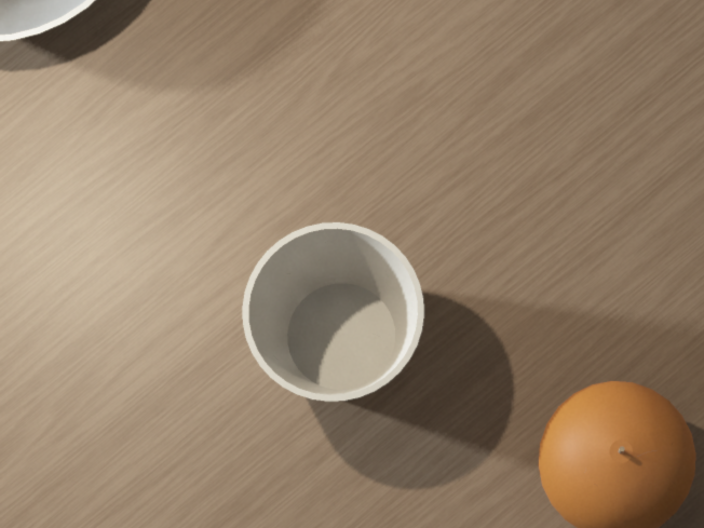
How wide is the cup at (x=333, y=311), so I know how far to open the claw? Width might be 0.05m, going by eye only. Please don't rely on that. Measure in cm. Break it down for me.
Distance ≈ 119.4 cm
Opposite edges: (252, 271), (412, 351)
Size in the image = √((412 - 252)² + (351 - 271)²) = 179 px
Focal length ≈ 2510 px
Actual size = distance · size in the image / focal length = 119.4 · 179 / 2510 = 8.5 cm
